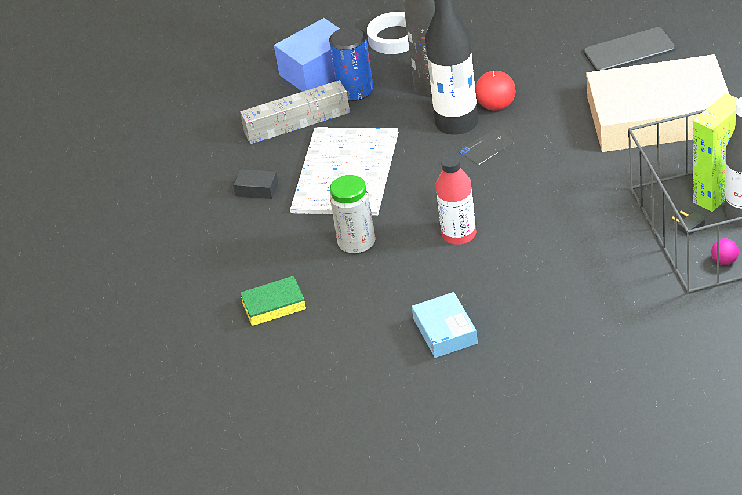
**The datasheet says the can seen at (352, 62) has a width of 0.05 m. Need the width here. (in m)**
The stated value is 0.05 m.

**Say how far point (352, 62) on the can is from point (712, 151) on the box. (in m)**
Straight line: 0.54 m.

